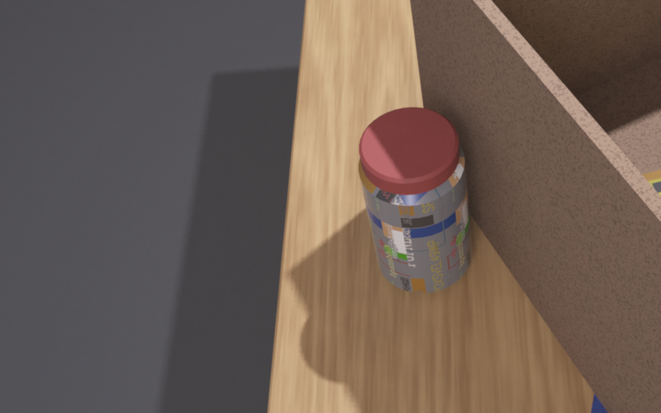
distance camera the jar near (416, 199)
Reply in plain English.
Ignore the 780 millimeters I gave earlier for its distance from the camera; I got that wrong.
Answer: The jar near (416, 199) has a depth from the camera of 632 millimeters.
